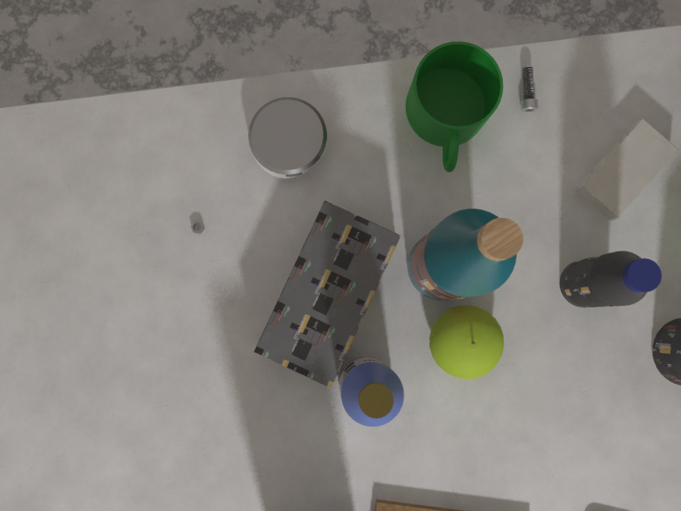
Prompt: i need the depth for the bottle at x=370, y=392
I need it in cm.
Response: Around 67.8 cm.

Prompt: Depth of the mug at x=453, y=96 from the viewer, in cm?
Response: Roughly 88.1 cm.

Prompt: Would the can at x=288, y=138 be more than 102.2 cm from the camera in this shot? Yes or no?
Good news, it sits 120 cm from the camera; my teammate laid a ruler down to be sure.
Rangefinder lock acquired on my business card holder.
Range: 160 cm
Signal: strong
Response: yes

